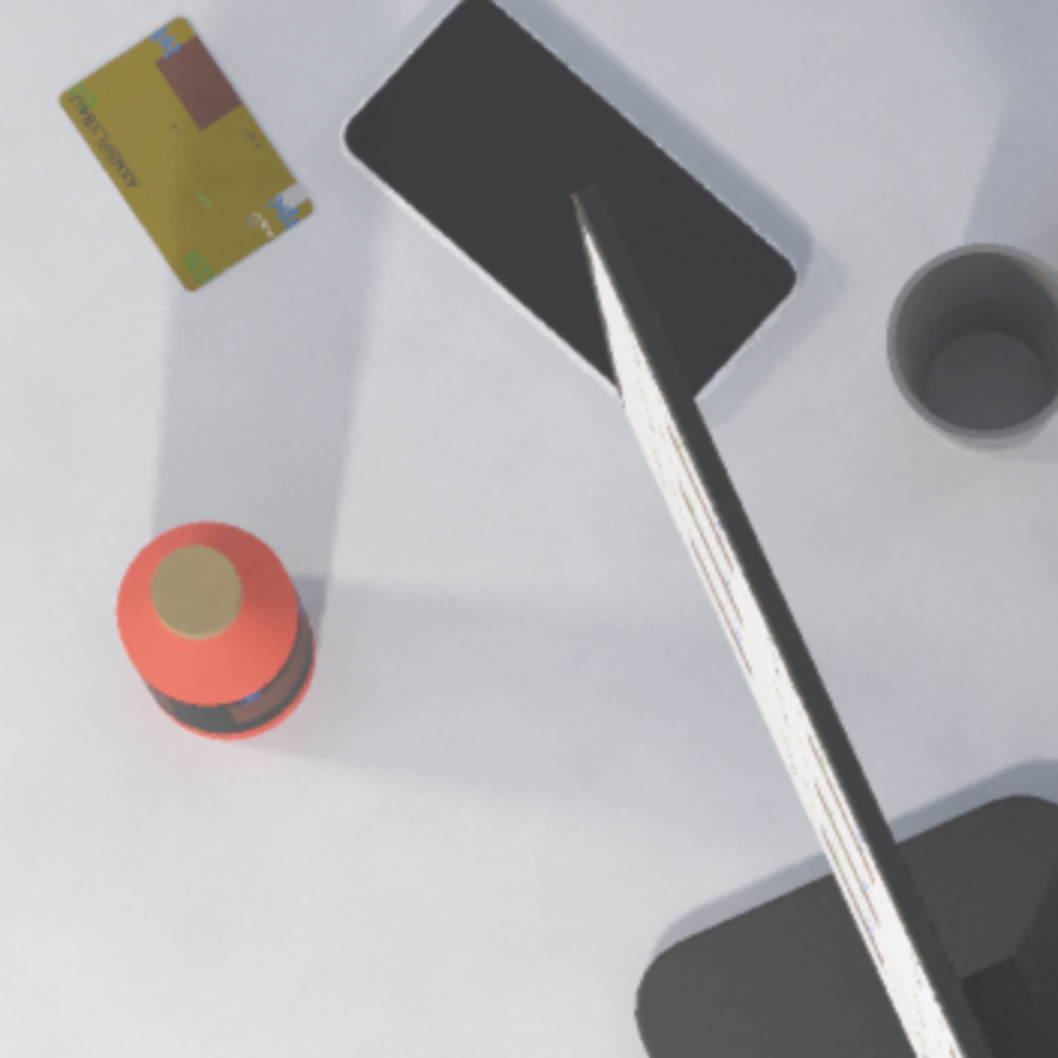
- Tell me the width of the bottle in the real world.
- I'd say 6 cm.
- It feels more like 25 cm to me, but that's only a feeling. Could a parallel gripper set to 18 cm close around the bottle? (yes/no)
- yes
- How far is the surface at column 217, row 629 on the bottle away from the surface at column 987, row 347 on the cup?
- Close to 31 cm.
